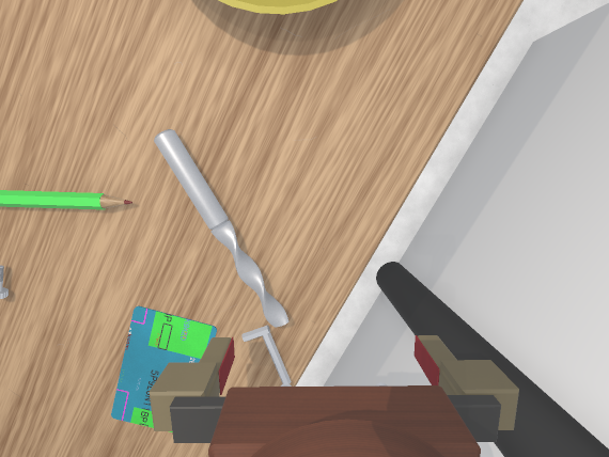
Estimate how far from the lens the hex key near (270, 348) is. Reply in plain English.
0.201 metres, roughly.
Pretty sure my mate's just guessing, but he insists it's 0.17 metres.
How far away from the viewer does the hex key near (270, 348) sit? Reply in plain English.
Somewhere near 0.201 metres.
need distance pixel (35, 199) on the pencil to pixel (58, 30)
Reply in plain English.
About 0.092 metres apart.
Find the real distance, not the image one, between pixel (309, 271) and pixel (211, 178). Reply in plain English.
That's roughly 0.082 metres.
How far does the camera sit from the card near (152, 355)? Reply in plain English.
0.203 metres or so.
